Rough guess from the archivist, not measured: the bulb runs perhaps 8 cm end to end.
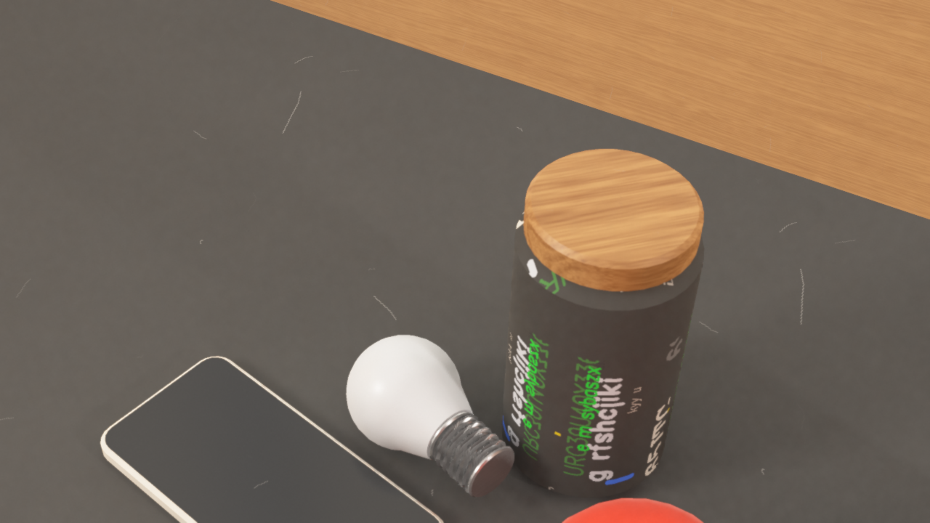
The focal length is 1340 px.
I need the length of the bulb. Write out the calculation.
Depth ~ 54.8 cm
Opposite edges: (354, 365), (514, 453)
Size in the image = sqrt((514 - 354)**2 + (453 - 365)**2) = 183 px
True size = depth * size in the image / focal length = 54.8 * 183 / 1340 = 7.5 cm
